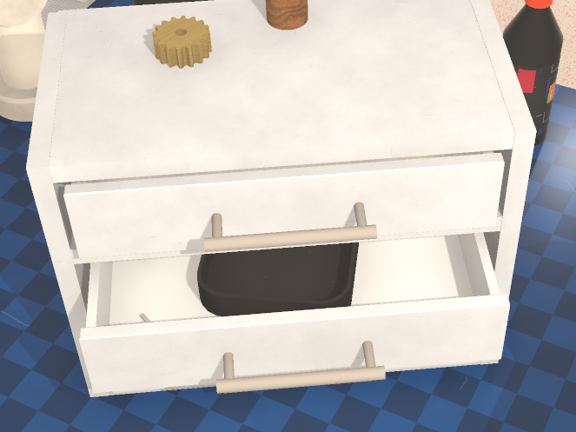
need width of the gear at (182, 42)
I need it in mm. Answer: approximately 46 millimetres
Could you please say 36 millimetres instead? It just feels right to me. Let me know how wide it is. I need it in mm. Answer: approximately 46 millimetres
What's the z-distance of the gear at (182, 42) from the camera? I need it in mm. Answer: approximately 893 millimetres
